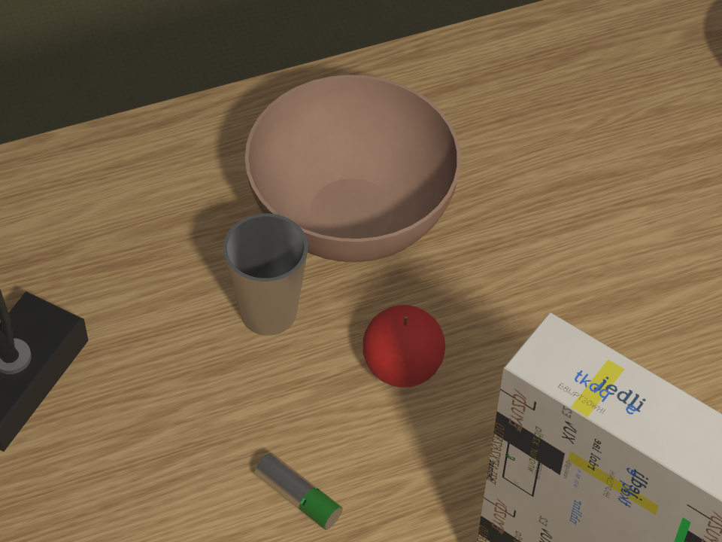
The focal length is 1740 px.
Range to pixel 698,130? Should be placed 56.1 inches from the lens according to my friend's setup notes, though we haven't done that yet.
60 inches
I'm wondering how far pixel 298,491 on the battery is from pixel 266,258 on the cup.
7.9 inches
